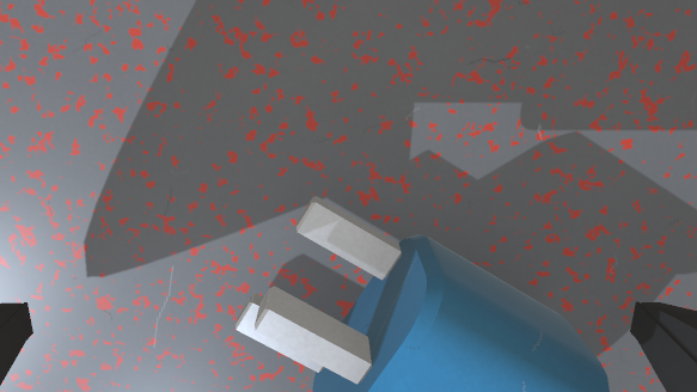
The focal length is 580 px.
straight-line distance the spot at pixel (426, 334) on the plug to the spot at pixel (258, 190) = 4.4 centimetres
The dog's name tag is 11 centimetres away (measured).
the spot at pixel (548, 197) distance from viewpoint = 11 centimetres
